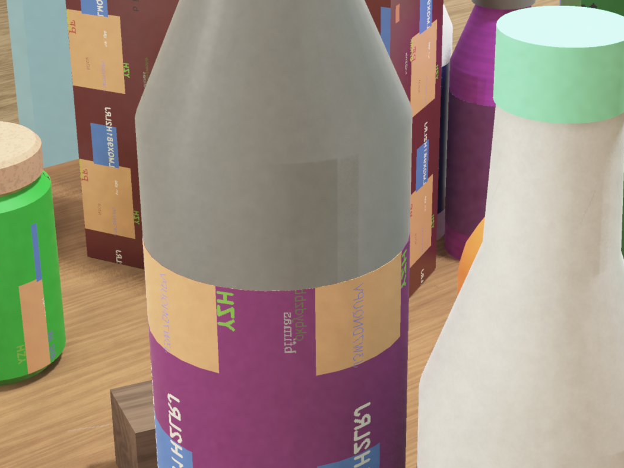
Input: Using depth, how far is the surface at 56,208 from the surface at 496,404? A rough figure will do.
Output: roughly 50 centimeters
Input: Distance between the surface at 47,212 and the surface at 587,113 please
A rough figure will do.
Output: roughly 34 centimeters
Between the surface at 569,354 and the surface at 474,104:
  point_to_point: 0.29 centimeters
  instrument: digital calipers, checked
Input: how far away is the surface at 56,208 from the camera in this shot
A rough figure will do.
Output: roughly 80 centimeters
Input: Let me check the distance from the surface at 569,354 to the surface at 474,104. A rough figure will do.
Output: About 37 centimeters, going by the photo. Is 0.29 centimeters a typo?
